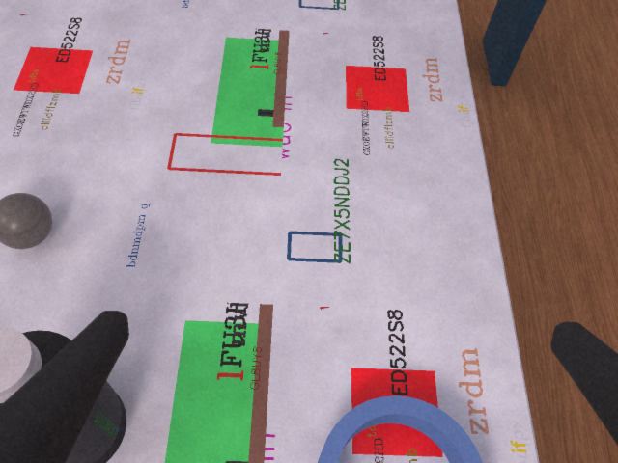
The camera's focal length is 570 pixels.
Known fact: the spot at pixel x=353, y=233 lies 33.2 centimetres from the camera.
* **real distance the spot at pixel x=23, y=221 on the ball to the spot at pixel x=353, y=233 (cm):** 17.7
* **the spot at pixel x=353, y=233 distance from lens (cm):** 33.2
